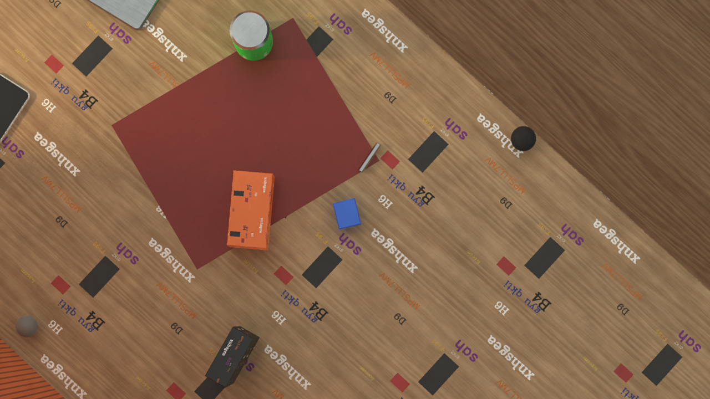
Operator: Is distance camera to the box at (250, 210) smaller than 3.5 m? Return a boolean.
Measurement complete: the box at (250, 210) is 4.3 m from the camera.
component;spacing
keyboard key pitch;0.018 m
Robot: False.
